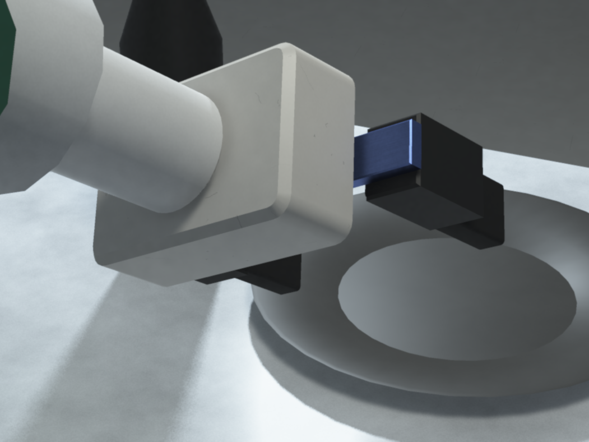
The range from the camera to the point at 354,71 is 306.2 cm.
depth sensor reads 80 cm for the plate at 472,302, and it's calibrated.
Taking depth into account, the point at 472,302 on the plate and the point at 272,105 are 39.6 cm apart.
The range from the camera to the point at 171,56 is 77.6 cm.
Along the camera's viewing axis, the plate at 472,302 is 80 cm out.
